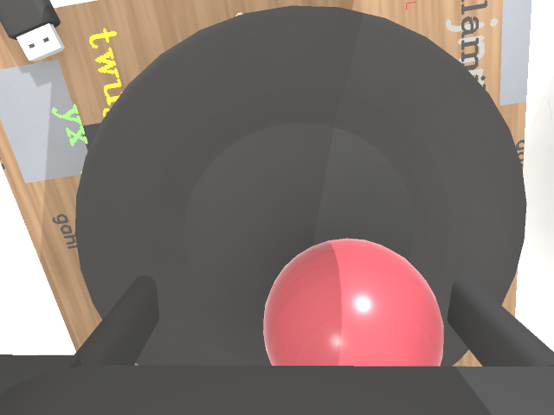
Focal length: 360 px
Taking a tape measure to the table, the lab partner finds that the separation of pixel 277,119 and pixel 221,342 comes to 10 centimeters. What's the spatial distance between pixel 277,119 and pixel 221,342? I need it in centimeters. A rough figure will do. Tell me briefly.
Based on your figure, 10 centimeters.
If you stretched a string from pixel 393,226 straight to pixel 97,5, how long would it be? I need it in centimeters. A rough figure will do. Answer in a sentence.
It comes to 14 centimeters.
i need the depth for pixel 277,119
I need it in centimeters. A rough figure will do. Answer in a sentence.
The camera is 13 centimeters from pixel 277,119.
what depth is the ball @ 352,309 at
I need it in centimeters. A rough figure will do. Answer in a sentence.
That's 10 centimeters.
